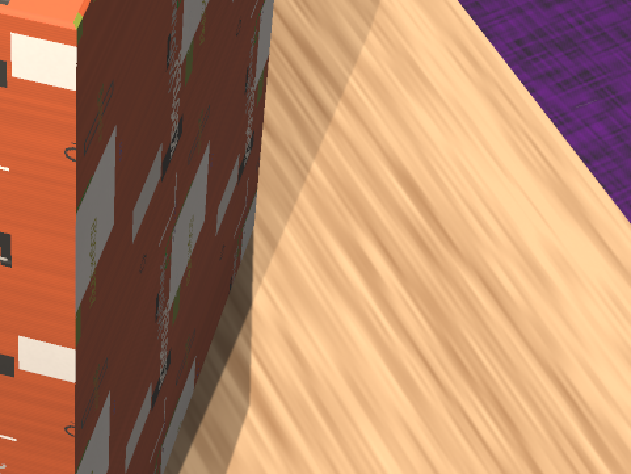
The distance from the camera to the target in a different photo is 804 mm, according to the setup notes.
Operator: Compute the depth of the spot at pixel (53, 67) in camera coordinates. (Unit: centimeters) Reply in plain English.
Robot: 36.7 centimetres from the camera.
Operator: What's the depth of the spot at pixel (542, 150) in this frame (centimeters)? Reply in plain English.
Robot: I'd say 64.2 centimetres.
